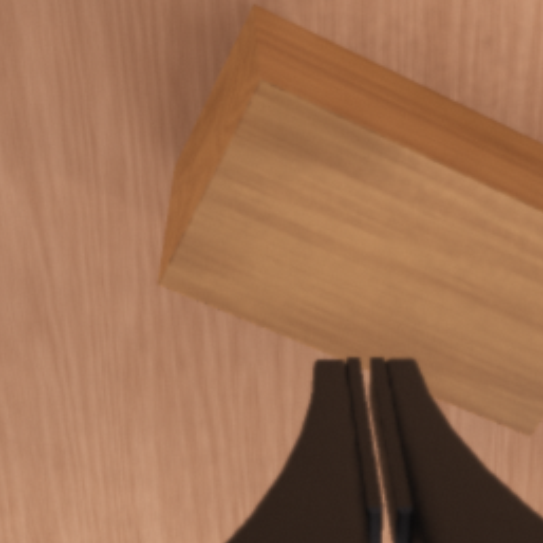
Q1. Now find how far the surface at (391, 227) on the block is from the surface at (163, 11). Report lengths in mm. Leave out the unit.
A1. 81

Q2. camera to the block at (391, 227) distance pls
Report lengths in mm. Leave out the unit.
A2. 186

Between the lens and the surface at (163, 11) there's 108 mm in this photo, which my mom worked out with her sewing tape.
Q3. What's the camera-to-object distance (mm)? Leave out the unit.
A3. 108

